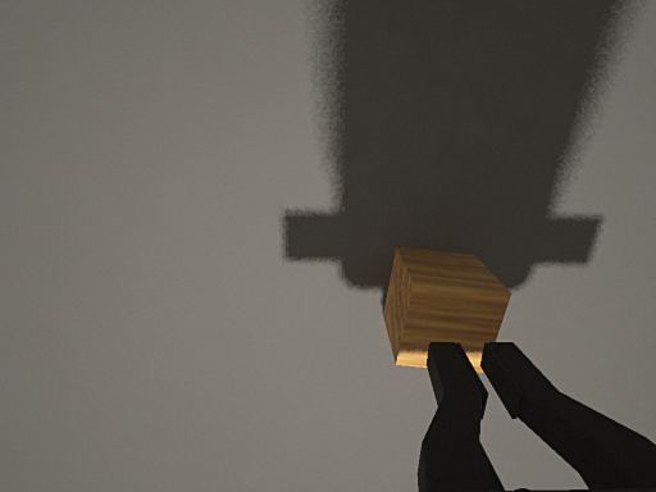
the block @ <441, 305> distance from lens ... 12.9cm
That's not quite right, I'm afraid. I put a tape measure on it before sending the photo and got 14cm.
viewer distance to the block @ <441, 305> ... 14cm
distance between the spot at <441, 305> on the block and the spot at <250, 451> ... 15.4cm
